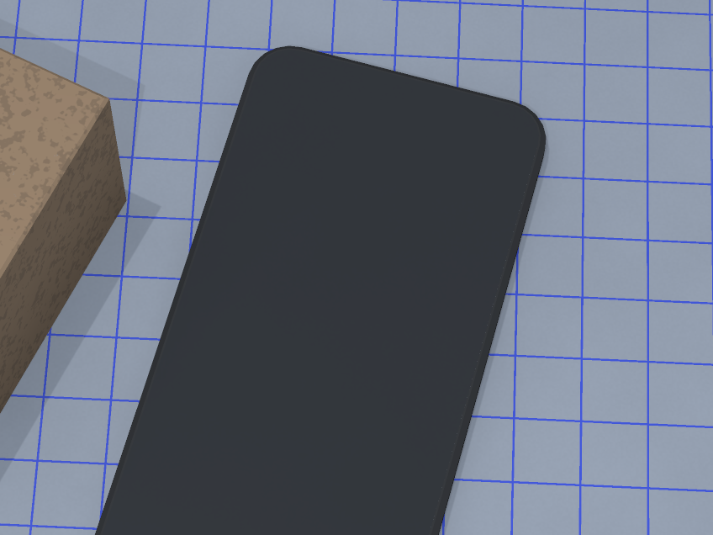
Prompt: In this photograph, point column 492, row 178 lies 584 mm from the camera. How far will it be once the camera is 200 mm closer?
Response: 384 mm.

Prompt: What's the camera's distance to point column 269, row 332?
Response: Roughly 568 mm.

